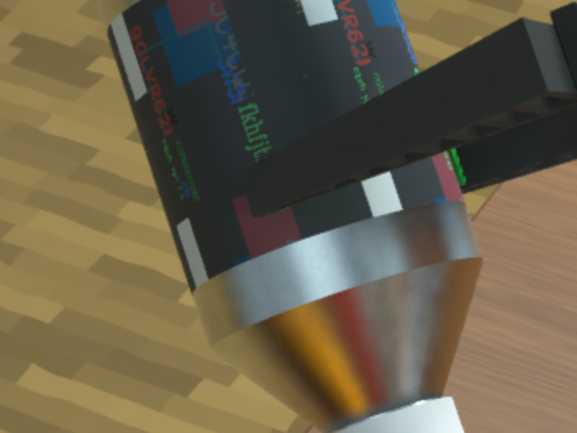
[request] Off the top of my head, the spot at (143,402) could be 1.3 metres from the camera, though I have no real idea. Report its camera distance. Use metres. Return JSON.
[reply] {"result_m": 1.732}
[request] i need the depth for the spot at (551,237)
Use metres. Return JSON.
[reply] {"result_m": 0.821}
